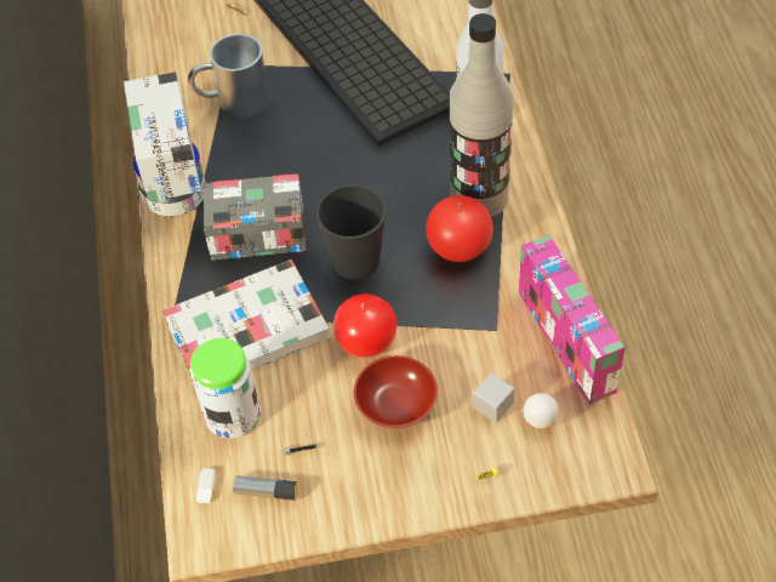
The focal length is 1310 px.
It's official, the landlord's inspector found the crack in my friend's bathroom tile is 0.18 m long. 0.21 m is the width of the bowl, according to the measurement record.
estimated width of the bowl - 0.21 m
